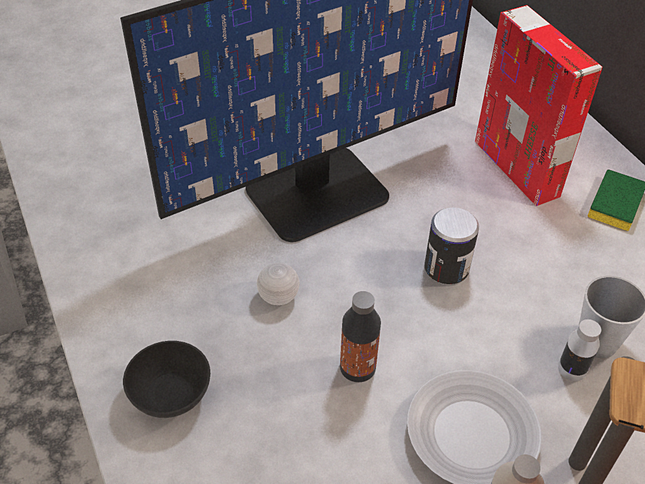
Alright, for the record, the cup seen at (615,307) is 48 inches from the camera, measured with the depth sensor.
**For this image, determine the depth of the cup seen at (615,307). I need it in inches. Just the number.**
48

